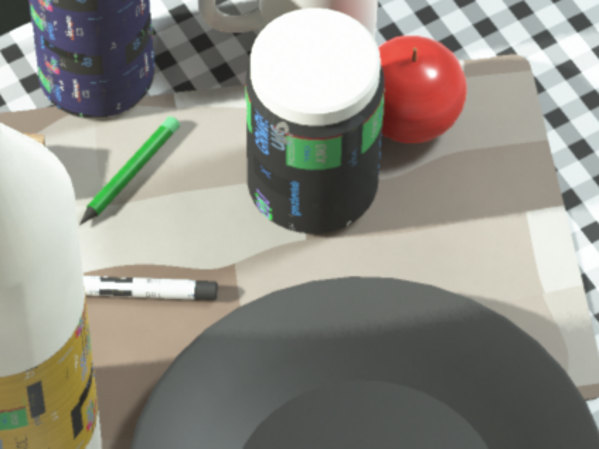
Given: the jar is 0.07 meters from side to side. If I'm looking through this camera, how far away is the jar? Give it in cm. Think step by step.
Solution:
Real size ≈ 7.0 cm (your figure)
Endpoints: (247, 121), (381, 121)
Size in the image = 381 - 247 = 134 px
Focal length ≈ 2730 px
Depth = focal length * real size / size in the image = 2730 * 7.0 / 134 = 142.6 cm
